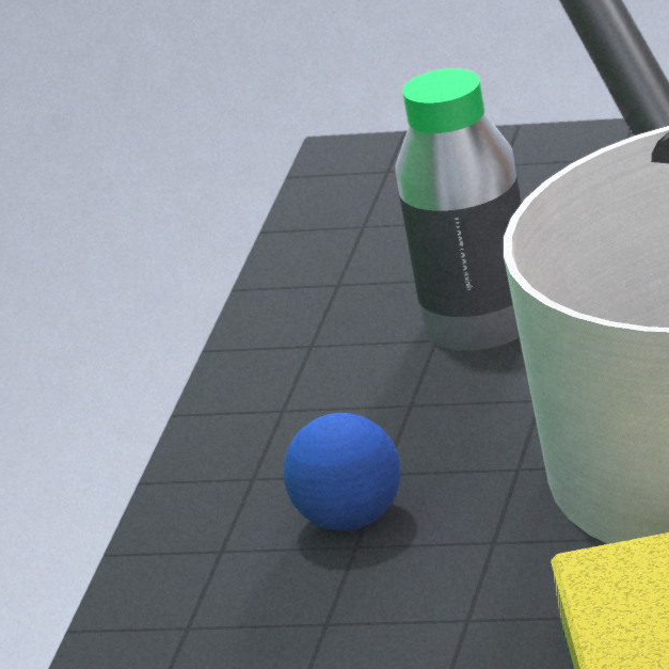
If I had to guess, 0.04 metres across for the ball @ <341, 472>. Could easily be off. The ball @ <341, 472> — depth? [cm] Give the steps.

Physical size ≈ 4.2 cm
Opposite edges: (284, 471), (400, 471)
Size in pixels = 400 − 284 = 116 px
Focal length ≈ 4050 px
Depth = focal length × physical size ÷ size in pixels = 4050 × 4.2 ÷ 116 = 146.6 cm
